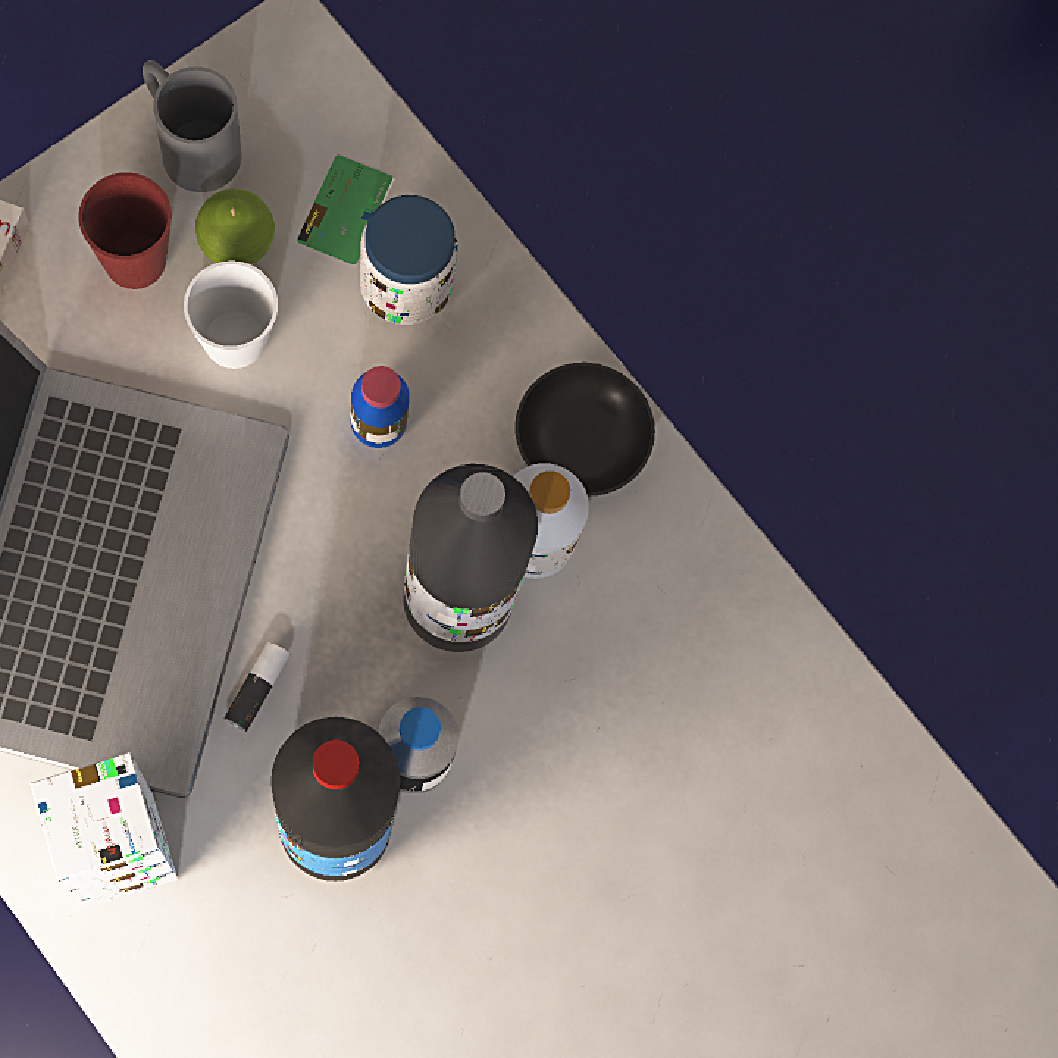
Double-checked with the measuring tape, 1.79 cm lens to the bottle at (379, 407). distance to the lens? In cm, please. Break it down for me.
1.79 cm can't be right, so I'll go by the picture.
Actual size: about 4.4 cm
Edges: (351, 407), (407, 407)
Size in the image = 407 - 351 = 56 px
Focal length: about 2280 px
Distance = focal length * actual size / size in the image = 2280 * 4.4 / 56 = 179.1 cm
